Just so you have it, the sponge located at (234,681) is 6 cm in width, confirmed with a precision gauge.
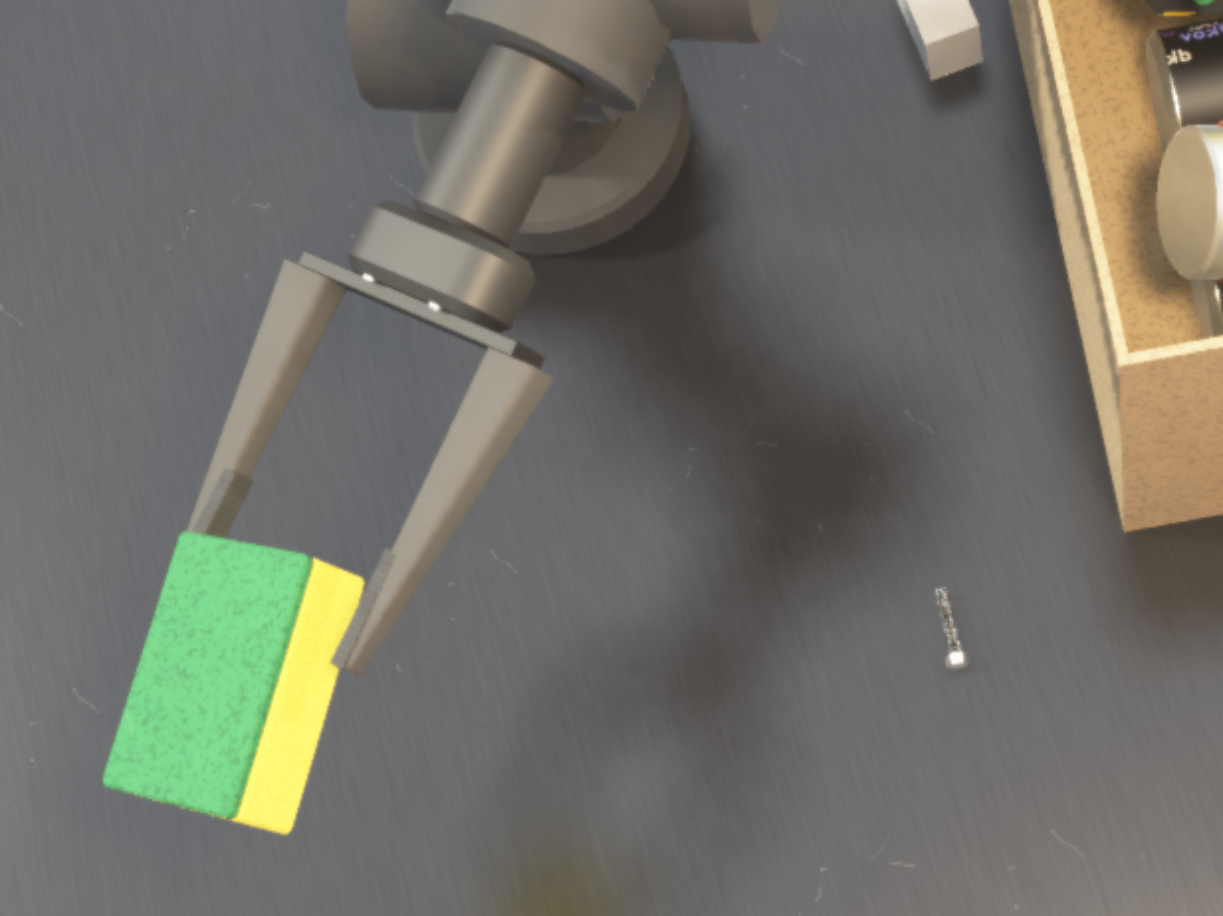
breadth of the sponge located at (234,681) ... 6 cm
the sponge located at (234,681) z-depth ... 85 cm
